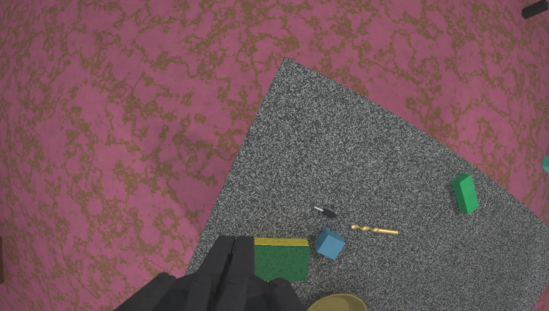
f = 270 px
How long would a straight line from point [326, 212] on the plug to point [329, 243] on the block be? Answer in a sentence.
Point [326, 212] on the plug and point [329, 243] on the block are 54 mm apart.
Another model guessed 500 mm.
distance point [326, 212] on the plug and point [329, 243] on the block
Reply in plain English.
Straight-line distance, point [326, 212] on the plug to point [329, 243] on the block: 54 mm.
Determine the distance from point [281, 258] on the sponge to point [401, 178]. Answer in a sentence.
A straight line from point [281, 258] on the sponge to point [401, 178] would be 252 mm long.
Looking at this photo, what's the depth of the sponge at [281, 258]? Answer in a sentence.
The z-distance from the camera to the sponge at [281, 258] is 411 mm.
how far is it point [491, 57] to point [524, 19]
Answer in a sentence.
Measured in 3D, the distance from point [491, 57] to point [524, 19] is 599 mm.
